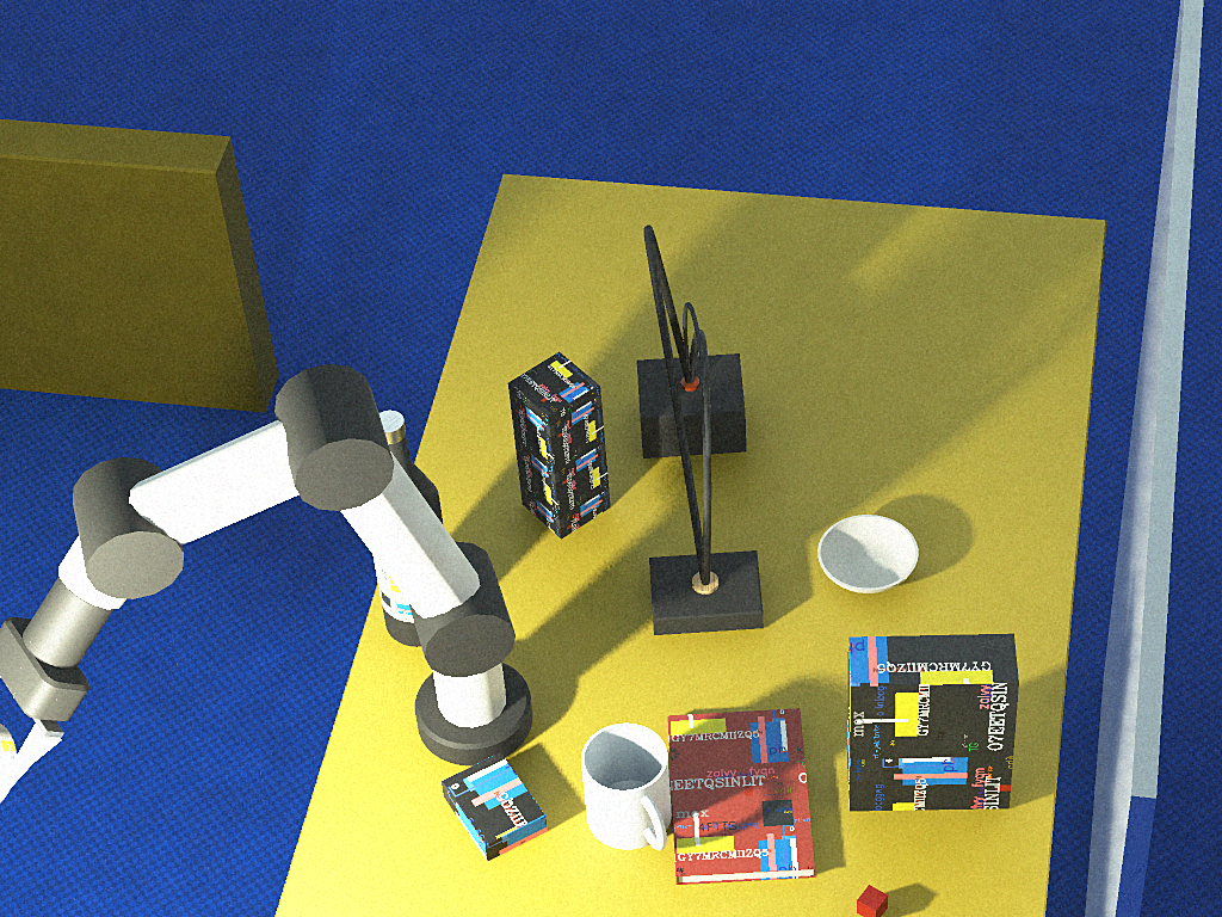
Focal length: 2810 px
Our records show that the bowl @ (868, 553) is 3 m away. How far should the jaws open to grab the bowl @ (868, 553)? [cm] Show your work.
Depth ≈ 300.0 cm (given)
Edges: (818, 554), (918, 554)
Size in pixels = 918 - 818 = 100 px
Actual size = depth · size in pixels / focal length = 300.0 · 100 / 2810 = 10.7 cm
